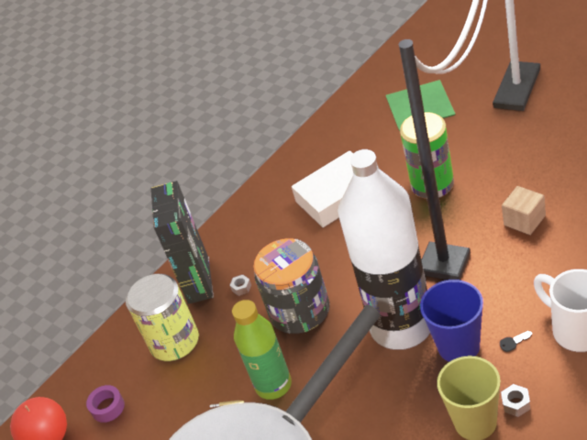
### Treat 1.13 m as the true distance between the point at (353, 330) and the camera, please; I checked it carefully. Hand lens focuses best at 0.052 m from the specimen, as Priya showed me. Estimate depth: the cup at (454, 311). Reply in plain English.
It's 1.23 m away.

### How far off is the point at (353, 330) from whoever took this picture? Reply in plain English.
It's 1.13 m away.

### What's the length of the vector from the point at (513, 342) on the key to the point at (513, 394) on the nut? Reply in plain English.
I get 0.07 m.

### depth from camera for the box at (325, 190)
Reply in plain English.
Depth: 1.42 m.

